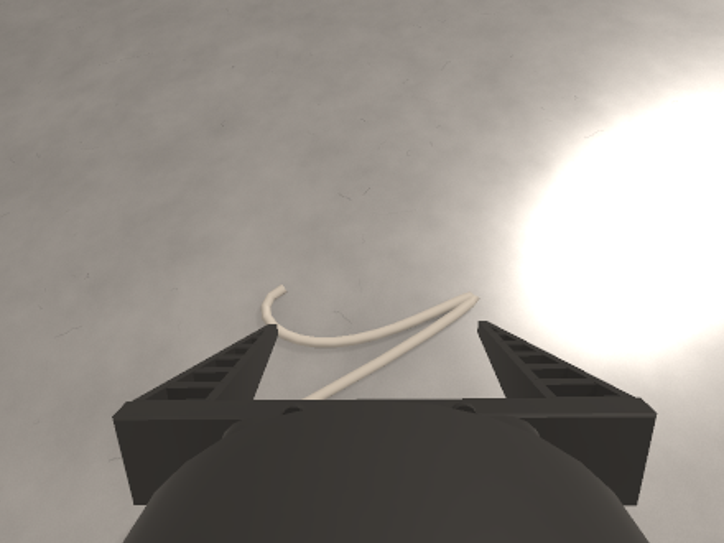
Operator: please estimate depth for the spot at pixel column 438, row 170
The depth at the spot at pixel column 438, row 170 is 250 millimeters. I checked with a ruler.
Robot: 250 millimeters.
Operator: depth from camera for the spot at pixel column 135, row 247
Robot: 248 millimeters.
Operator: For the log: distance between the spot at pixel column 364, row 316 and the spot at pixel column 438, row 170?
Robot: 112 millimeters.
